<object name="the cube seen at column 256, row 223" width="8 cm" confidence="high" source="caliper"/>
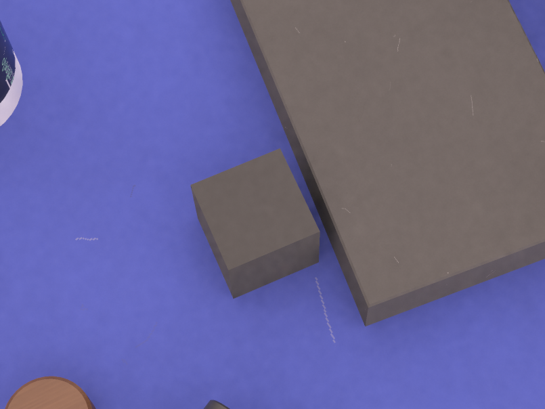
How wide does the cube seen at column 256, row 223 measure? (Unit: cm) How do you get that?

Physical size ≈ 8.0 cm (given)
Answer: 8.0 cm
